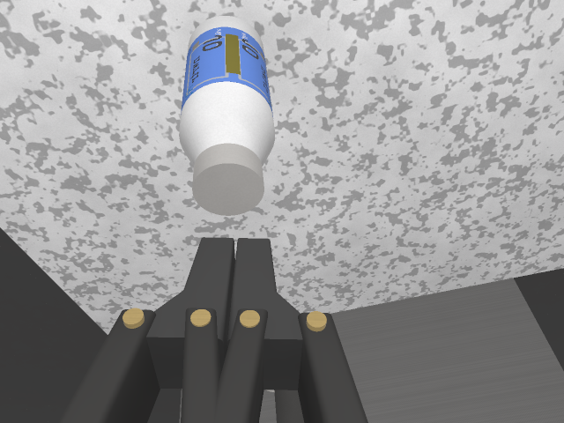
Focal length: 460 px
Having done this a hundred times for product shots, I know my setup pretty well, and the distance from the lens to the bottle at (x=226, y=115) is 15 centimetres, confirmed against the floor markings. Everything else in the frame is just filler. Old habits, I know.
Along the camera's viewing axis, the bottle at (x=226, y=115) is 15 centimetres out.
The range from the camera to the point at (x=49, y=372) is 151 centimetres.
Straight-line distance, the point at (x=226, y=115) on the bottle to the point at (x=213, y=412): 10 centimetres.
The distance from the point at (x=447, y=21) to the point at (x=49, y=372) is 166 centimetres.
